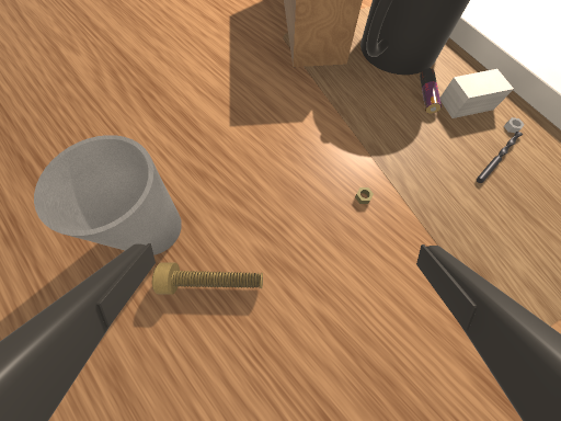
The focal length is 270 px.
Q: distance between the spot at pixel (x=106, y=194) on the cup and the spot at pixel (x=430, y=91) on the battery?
31 centimetres.
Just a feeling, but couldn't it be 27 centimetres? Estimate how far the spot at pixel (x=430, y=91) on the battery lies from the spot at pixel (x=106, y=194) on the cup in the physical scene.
31 centimetres.
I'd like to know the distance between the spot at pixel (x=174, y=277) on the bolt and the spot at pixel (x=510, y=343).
19 centimetres.
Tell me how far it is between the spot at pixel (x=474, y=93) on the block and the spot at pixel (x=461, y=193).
10 centimetres.
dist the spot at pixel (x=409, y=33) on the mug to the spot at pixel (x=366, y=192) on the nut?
17 centimetres.
